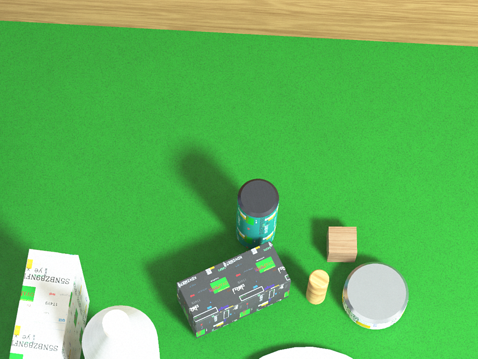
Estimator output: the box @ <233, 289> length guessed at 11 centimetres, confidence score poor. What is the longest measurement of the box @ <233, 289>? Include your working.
Distance from the camera ≈ 193.4 cm
Edges: (183, 311), (283, 266)
Size in pixels = sqrt((283 - 183)^2 + (311 - 266)^2) = 110 px
Focal length ≈ 1490 px
Physical size = distance from the camera * size in pixels / focal length = 193.4 * 110 / 1490 = 14.3 cm
